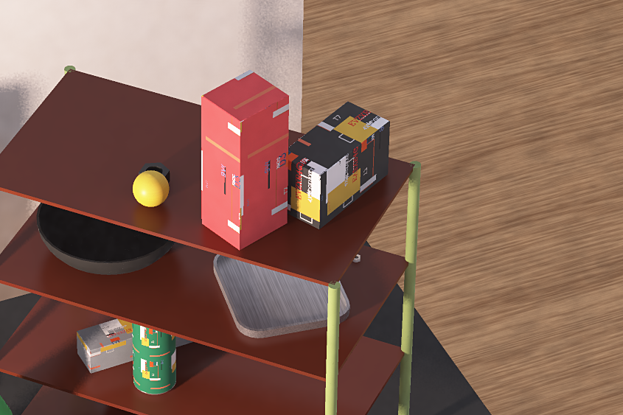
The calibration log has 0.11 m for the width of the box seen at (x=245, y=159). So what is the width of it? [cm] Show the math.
Physical span ≈ 11.0 cm, as given
There's nothing to calculate: the width is 11.0 cm.
